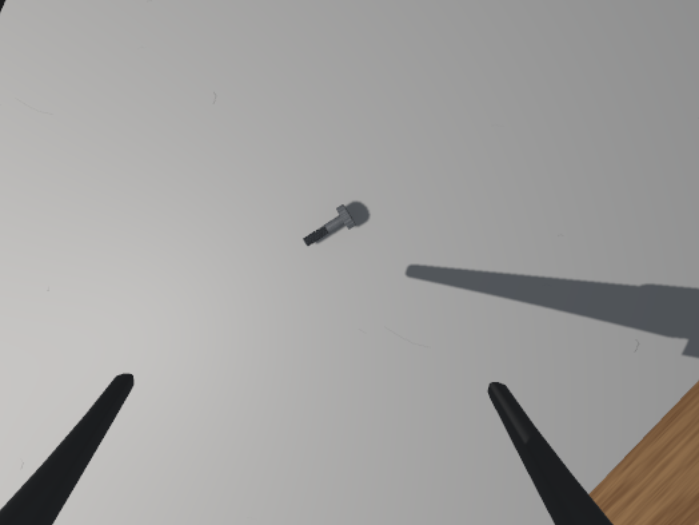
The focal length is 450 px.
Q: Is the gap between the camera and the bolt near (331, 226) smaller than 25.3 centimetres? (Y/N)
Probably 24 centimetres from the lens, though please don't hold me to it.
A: Y
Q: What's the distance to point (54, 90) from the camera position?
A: Roughly 23.7 centimetres from the viewpoint.
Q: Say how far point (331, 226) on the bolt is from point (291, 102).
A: Approximately 6.6 centimetres.
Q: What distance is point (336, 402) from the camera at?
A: Approximately 22.9 centimetres.
